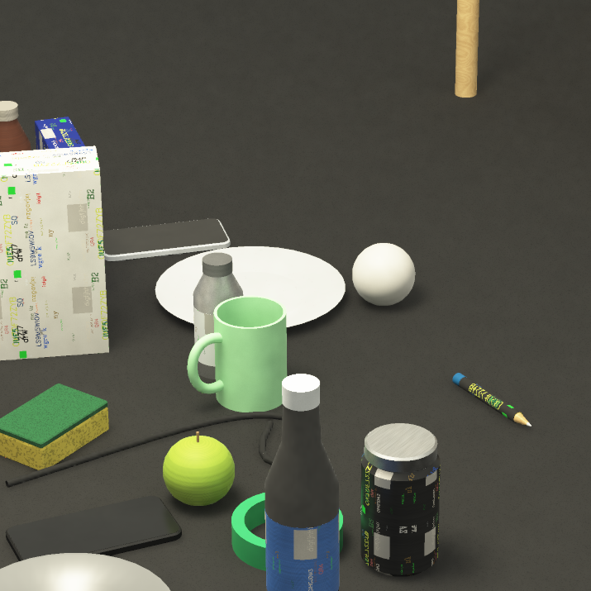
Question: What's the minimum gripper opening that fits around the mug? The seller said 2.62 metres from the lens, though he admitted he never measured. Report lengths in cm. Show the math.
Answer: Distance: about 218.9 cm
Opposite edges: (189, 354), (286, 354)
Size in the image = 286 - 189 = 97 px
Focal length: about 2260 px
True size = distance * size in the image / focal length = 218.9 * 97 / 2260 = 9.4 cm
